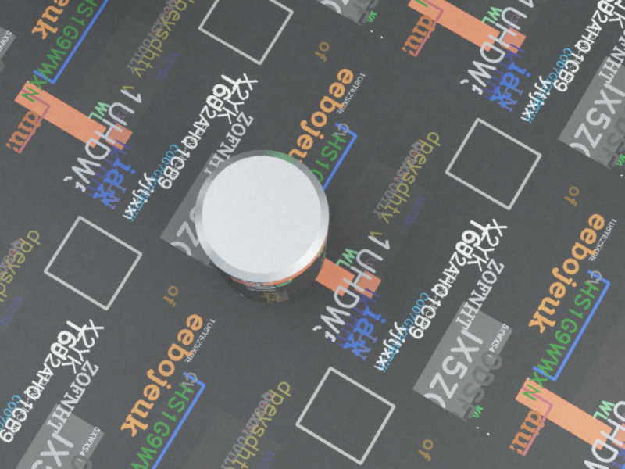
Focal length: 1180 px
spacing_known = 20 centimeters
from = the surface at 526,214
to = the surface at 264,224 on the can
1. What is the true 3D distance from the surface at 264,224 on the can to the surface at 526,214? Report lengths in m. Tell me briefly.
Based on your figure, 0.2 m.
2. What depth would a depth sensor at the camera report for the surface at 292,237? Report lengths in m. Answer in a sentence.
The camera is 0.59 m from the surface at 292,237.
